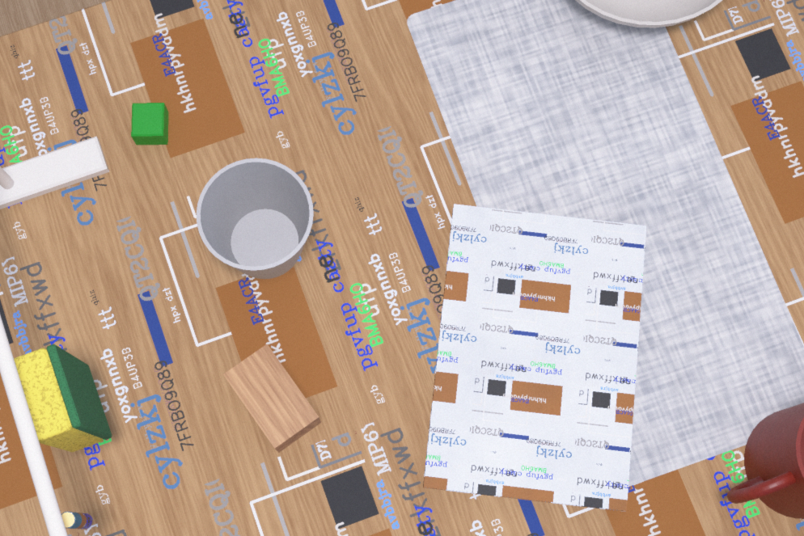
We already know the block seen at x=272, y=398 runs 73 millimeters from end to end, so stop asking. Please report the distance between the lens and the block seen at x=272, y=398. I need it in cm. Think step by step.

True size = 7.3 cm, as given
Edge pixels: (245, 359), (299, 437)
Size in the image = √((299 - 245)² + (437 - 359)²) = 95 px
Focal length ≈ 1080 px
Depth = focal length × true size / size in the image = 1080 × 7.3 / 95 = 83.0 cm
